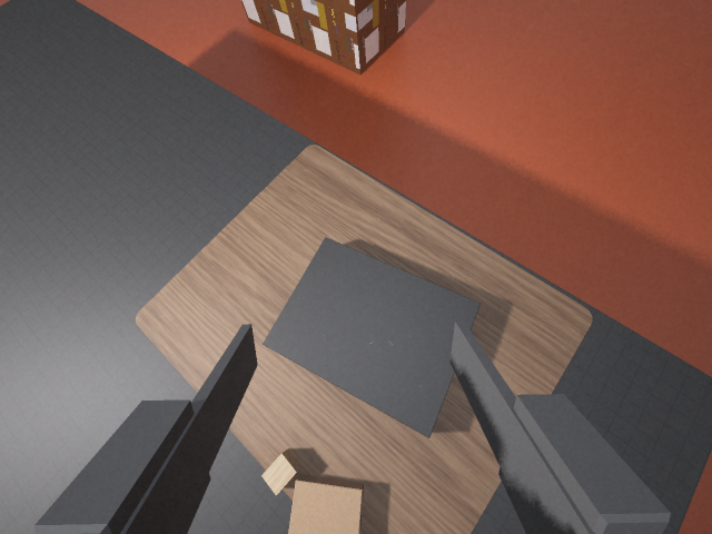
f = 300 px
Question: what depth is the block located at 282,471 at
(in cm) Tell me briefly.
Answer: It's roughly 34.2 centimetres from the lens.

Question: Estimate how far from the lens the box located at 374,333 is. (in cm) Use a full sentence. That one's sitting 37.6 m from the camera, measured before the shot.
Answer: It looks closer to 37.6 centimetres, so I'd double-check that 37.6 m.

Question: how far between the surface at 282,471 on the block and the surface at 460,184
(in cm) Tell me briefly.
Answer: Around 116.9 centimetres.

